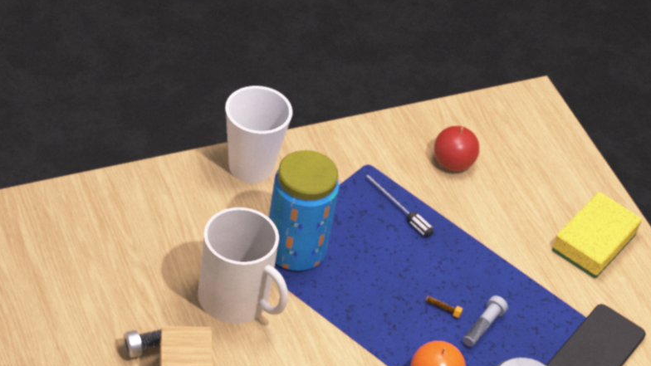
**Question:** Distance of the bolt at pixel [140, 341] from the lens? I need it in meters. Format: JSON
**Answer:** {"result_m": 1.83}

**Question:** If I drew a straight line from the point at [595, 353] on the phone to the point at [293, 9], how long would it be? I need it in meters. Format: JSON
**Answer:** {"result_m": 1.75}

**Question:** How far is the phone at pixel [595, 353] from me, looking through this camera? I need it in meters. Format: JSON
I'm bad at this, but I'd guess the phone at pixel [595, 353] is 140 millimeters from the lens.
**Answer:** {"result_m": 1.92}

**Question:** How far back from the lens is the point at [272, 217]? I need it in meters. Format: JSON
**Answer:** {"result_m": 1.92}

